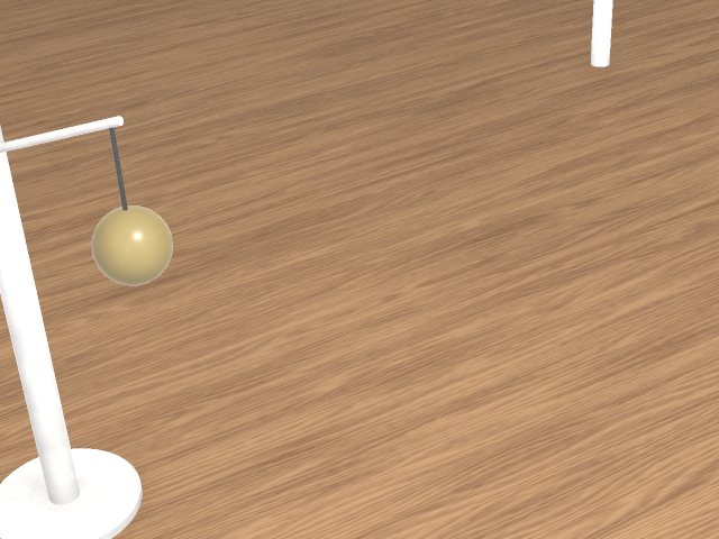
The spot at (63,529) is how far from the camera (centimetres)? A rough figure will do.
102
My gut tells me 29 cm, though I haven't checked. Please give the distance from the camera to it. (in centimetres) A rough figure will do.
102
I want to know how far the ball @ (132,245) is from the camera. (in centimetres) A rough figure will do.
84
